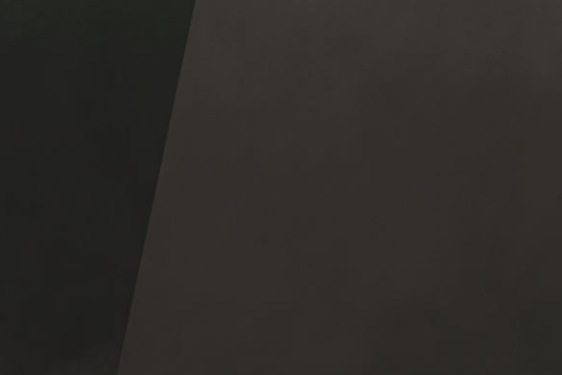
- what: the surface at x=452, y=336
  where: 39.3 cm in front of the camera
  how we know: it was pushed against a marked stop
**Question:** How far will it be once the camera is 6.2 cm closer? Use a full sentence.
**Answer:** It works out to 33.1 cm.

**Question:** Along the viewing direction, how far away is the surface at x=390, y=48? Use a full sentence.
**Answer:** The range from the camera to the surface at x=390, y=48 is 35.2 cm.

